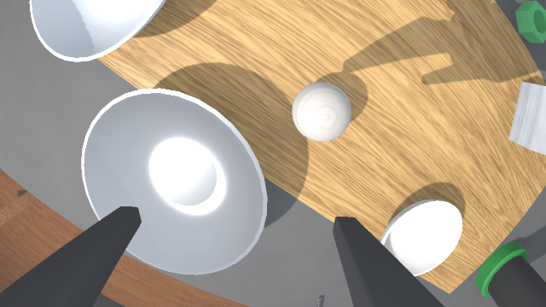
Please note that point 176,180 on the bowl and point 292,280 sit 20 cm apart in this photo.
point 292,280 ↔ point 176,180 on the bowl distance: 20 cm
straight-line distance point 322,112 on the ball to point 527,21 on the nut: 29 cm
